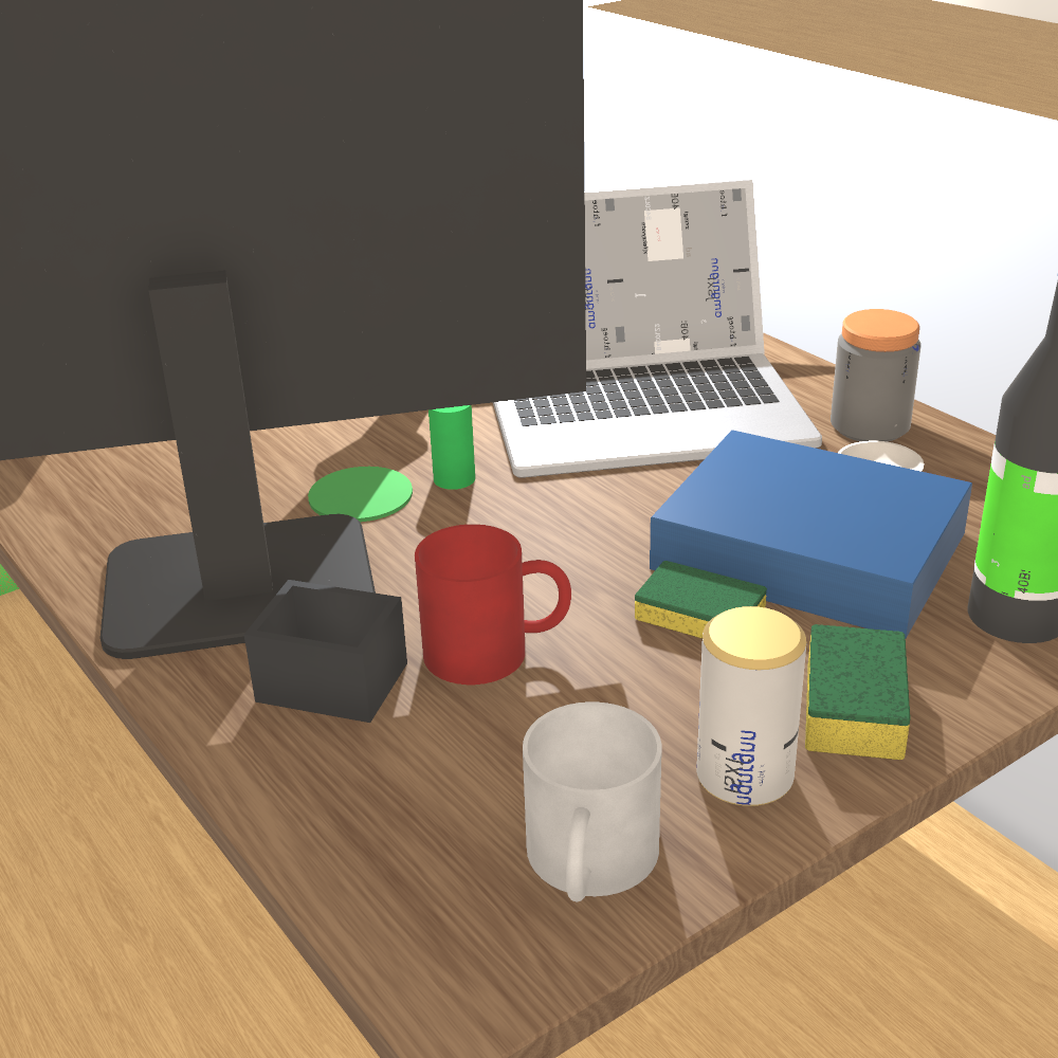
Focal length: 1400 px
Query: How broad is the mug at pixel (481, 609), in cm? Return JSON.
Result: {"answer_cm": 11.6}
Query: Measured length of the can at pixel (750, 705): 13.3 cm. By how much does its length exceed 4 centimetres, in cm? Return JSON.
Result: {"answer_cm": 9.3}
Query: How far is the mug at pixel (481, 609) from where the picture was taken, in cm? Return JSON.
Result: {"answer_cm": 102.2}
